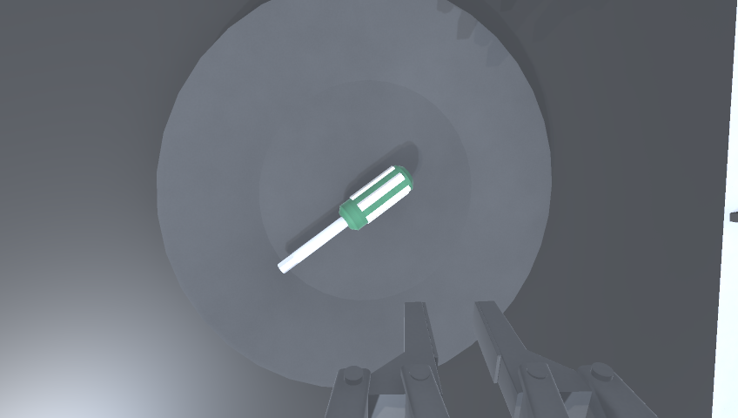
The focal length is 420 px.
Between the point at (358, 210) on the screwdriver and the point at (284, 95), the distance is 74 mm.
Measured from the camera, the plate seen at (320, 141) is 238 mm away.
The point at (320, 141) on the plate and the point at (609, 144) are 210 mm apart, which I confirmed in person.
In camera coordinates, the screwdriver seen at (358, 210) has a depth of 233 mm.
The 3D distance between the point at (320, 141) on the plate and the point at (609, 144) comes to 210 mm.
